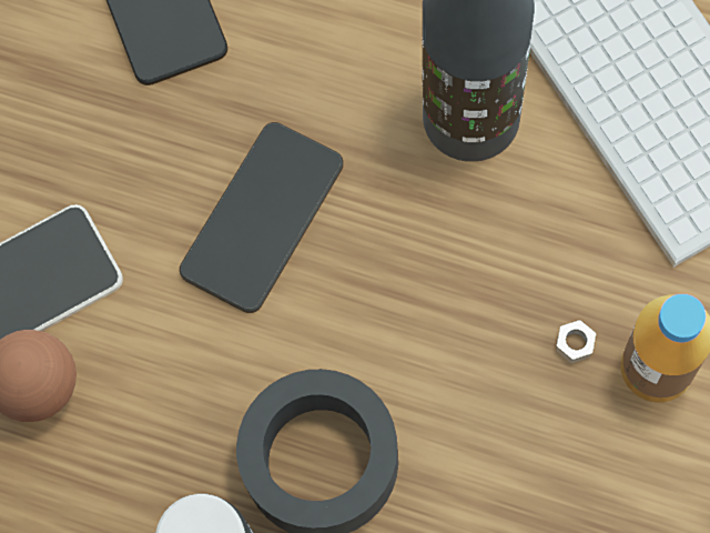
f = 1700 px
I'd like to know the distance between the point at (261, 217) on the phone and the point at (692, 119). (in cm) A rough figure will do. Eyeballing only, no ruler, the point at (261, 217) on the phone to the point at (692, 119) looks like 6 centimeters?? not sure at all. ~34 centimeters
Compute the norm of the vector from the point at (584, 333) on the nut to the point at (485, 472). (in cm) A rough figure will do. ~13 centimeters
